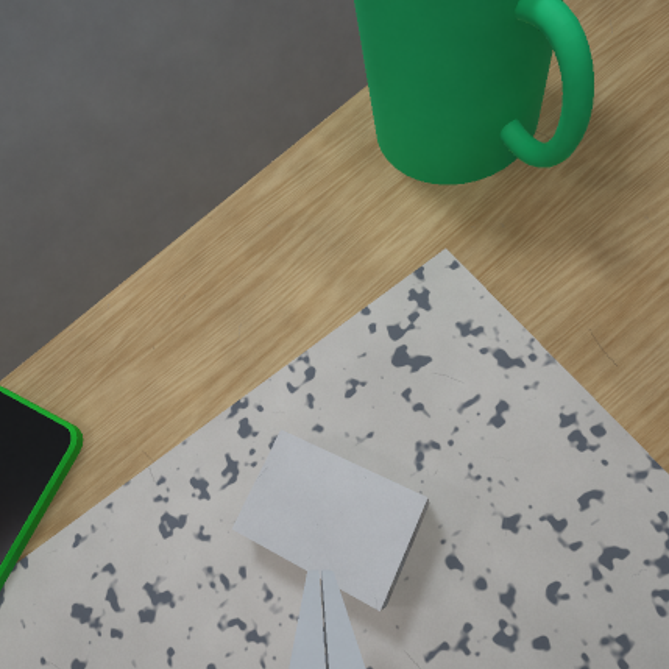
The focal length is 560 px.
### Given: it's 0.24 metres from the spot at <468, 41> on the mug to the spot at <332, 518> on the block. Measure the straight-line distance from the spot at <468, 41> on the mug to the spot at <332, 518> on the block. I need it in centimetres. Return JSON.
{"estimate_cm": 24}

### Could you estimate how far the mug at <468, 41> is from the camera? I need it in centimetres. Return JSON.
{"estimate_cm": 27.4}

